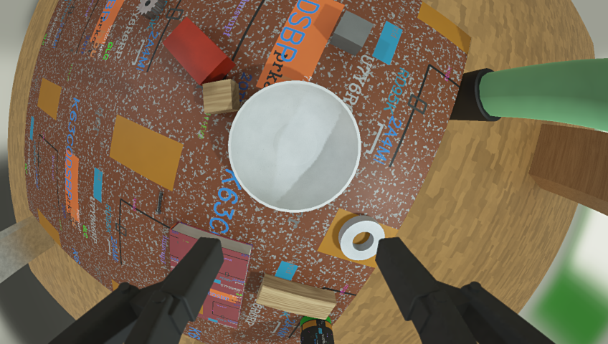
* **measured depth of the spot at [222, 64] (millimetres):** 226
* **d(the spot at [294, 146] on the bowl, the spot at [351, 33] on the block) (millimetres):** 158
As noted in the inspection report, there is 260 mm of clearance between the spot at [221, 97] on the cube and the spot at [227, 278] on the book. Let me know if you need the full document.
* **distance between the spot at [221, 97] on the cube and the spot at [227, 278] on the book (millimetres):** 260
